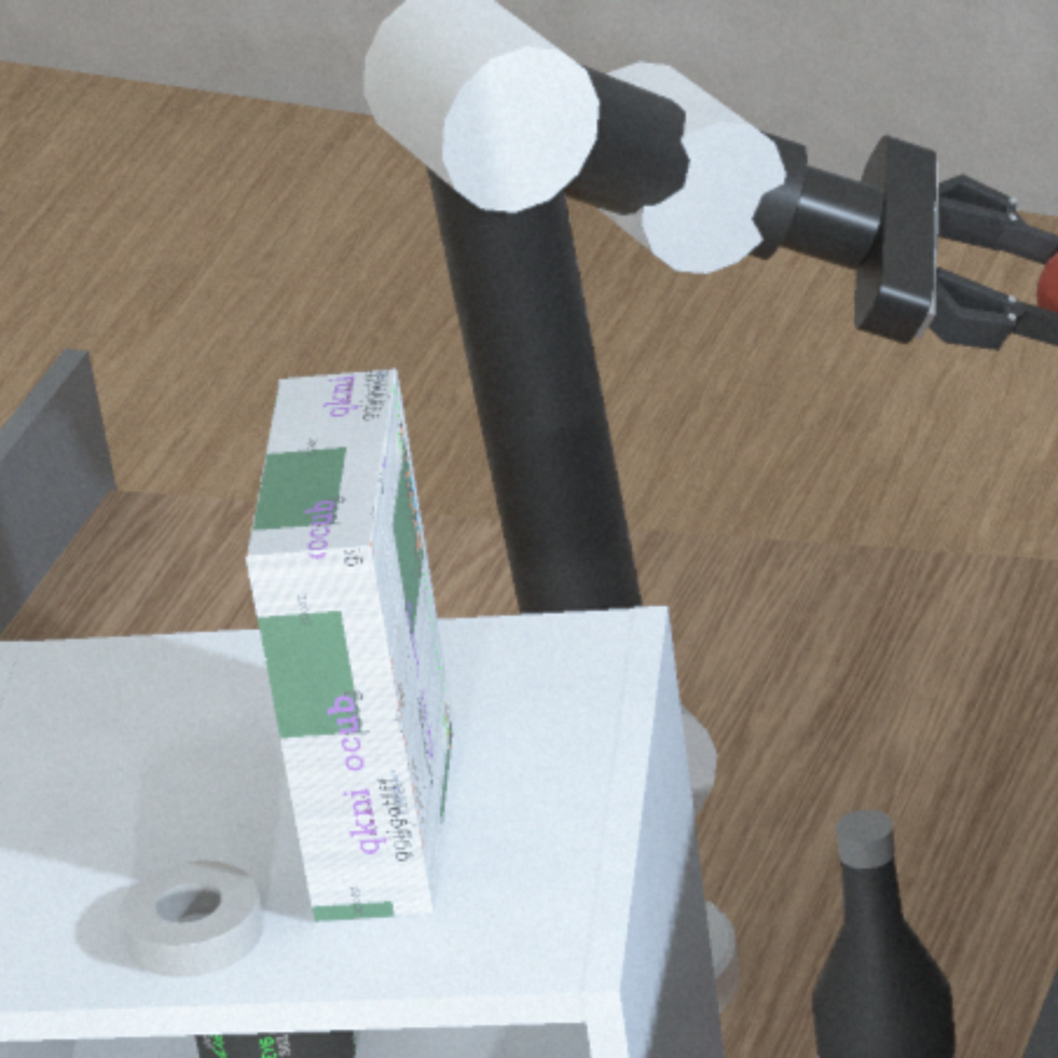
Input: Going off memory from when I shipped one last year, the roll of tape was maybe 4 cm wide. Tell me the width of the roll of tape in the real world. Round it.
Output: approx. 6 cm
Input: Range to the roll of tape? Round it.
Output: approx. 206 cm
